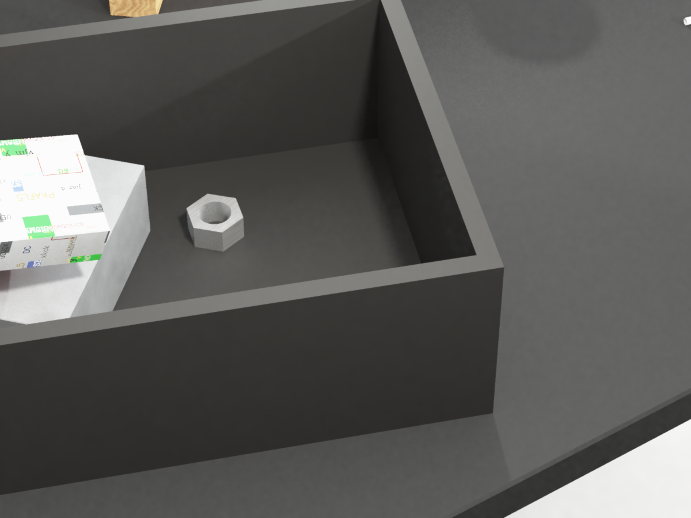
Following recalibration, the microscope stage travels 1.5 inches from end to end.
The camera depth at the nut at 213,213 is 50.4 inches.
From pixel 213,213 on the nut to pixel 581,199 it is 9.4 inches.
